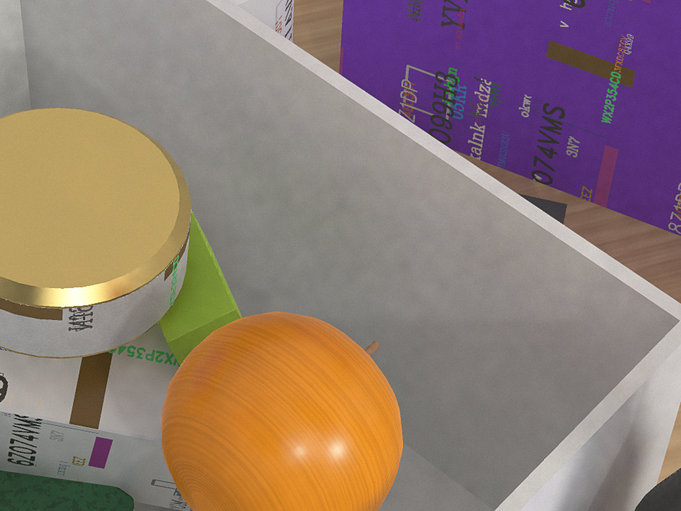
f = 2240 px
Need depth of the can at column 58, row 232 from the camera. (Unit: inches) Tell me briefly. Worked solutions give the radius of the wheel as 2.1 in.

Maybe 28 in.

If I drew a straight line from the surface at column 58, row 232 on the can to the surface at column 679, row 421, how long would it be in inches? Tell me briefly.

About 11 in, straight-line.

